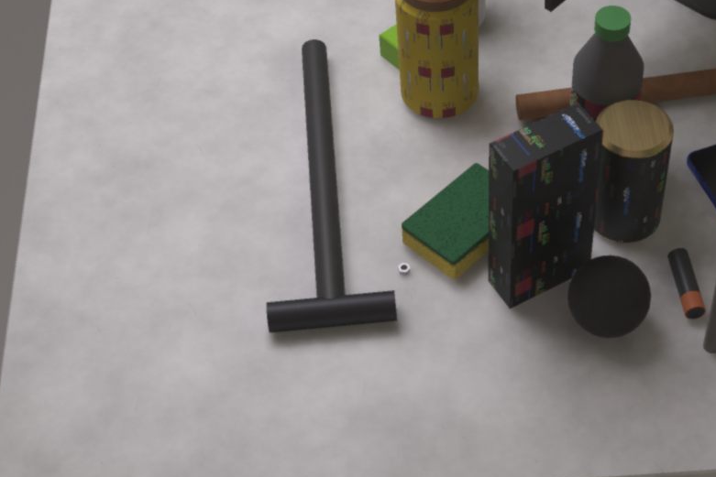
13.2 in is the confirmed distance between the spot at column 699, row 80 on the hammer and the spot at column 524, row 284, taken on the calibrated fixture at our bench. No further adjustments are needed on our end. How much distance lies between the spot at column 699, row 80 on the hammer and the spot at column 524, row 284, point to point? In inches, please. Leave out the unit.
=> 13.2
